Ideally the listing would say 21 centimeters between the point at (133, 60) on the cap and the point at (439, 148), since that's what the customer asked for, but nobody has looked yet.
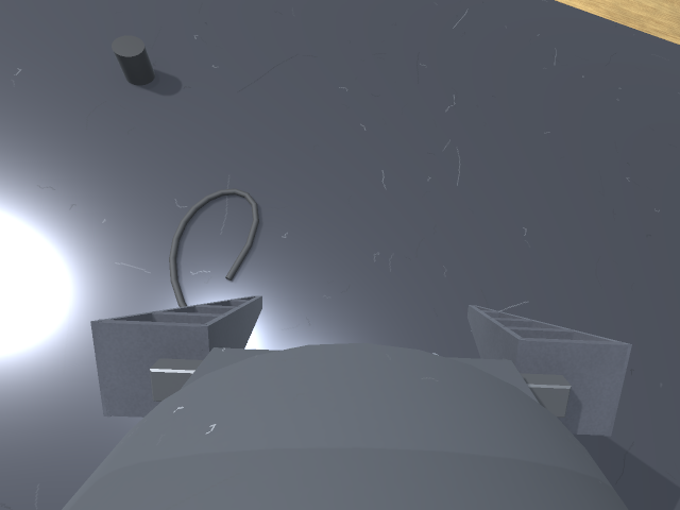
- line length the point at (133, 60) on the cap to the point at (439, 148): 18.6 centimeters
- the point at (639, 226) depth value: 25.7 centimeters
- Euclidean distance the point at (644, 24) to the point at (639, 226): 170.5 centimeters
